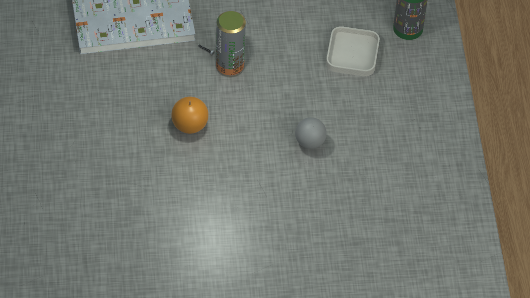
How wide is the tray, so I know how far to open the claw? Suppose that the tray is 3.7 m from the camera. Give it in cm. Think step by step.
Distance ≈ 370.0 cm, as given
Opposite edges: (328, 47), (376, 54)
Size in pixels = √((376 − 328)² + (54 − 47)²) = 49 px
Focal length ≈ 1990 px
Physical size = distance × size in pixels ÷ focal length = 370.0 × 49 ÷ 1990 = 9.1 cm
